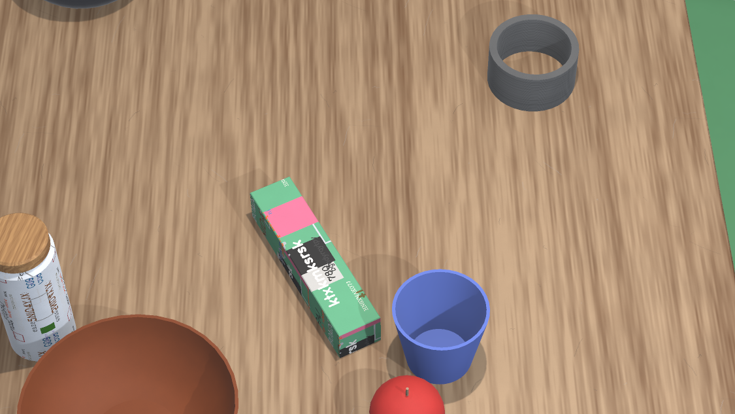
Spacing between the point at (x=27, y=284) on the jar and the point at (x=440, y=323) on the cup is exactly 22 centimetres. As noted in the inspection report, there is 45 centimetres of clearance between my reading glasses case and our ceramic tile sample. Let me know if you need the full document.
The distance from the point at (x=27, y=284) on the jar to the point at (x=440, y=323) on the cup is 22 centimetres.
